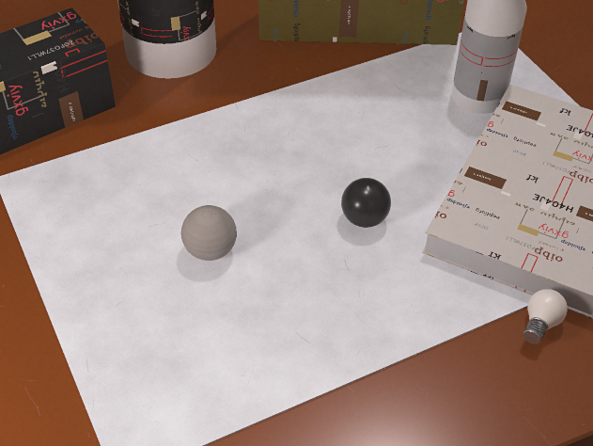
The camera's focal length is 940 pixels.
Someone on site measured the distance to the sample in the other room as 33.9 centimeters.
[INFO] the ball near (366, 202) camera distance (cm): 72.7
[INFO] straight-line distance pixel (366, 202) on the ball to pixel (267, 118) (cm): 16.2
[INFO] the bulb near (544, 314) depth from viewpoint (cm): 67.4
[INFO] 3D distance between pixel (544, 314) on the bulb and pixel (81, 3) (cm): 57.3
